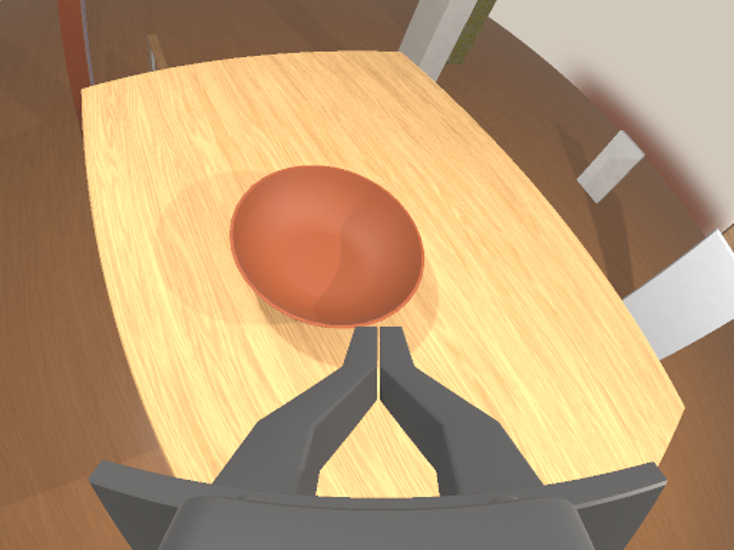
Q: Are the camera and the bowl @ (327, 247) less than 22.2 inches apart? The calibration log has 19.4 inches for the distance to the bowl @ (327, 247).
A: Yes
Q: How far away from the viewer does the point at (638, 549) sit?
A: The depth is 52.2 inches.
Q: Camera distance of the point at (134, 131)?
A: The depth is 19.8 inches.
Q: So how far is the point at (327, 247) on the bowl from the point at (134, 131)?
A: 14.8 inches
